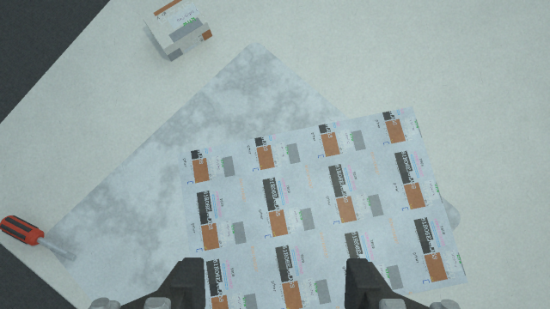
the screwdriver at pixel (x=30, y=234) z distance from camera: 16.4 inches
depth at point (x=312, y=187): 17 inches
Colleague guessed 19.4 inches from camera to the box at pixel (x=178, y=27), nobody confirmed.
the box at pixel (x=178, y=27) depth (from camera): 18.2 inches
